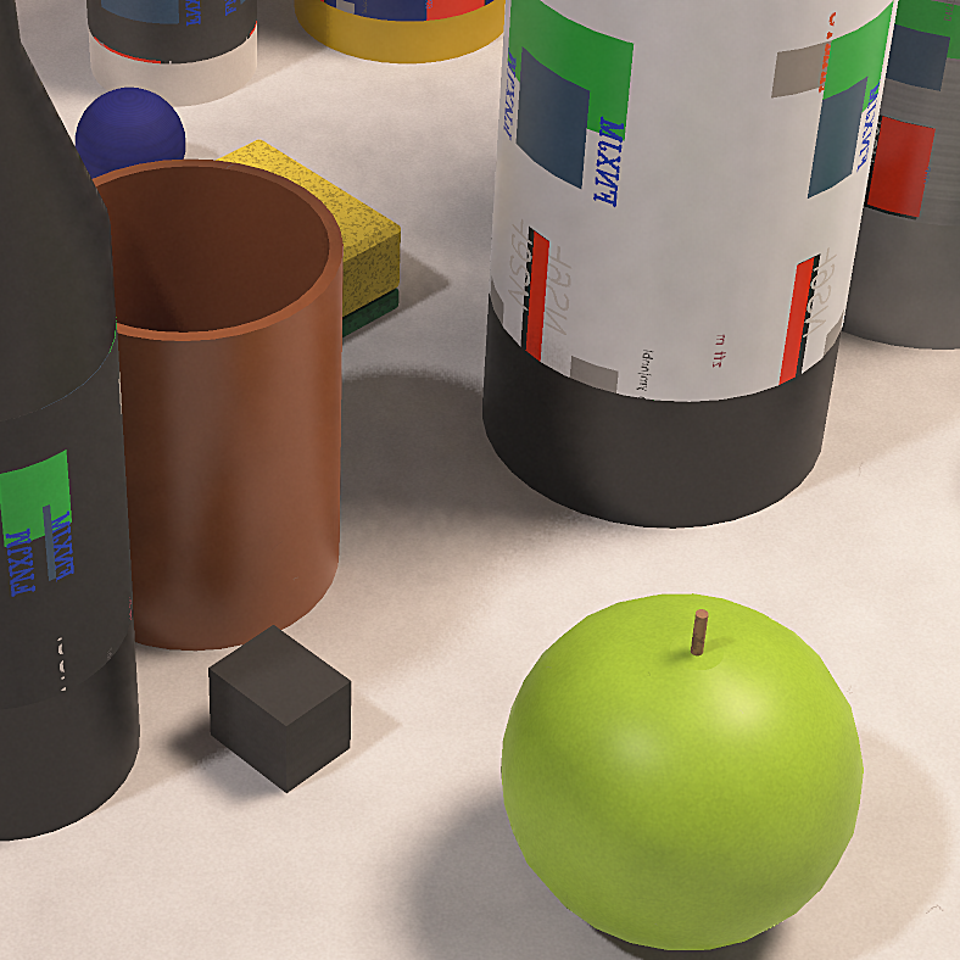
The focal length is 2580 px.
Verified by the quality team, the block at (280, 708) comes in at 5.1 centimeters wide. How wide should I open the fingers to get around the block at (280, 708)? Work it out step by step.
Actual span: about 5.1 cm, as given
So the width is 5.1 cm.
